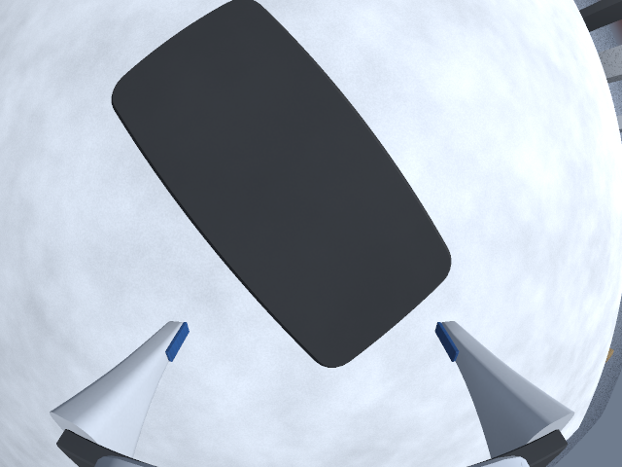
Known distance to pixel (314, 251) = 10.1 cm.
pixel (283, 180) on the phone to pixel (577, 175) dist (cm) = 21.2
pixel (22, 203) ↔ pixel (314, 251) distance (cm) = 15
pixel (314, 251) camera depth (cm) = 10.1
